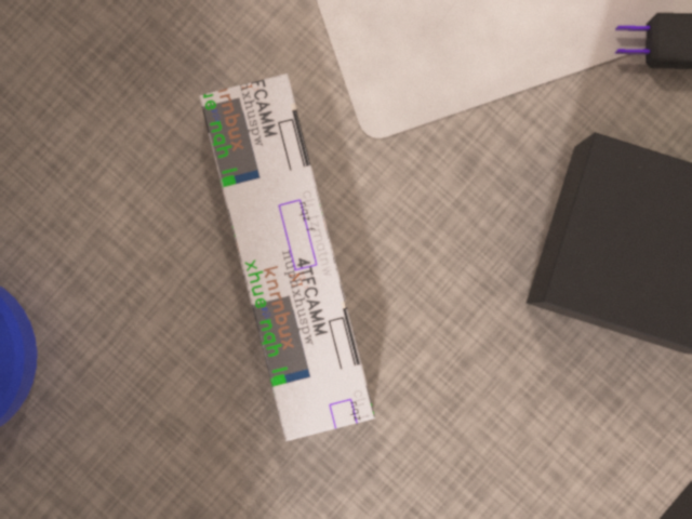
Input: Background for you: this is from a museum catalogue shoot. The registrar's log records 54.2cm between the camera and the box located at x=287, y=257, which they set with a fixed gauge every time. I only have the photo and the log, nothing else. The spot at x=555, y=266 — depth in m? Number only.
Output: 0.529
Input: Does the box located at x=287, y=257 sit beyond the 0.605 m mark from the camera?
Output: No.
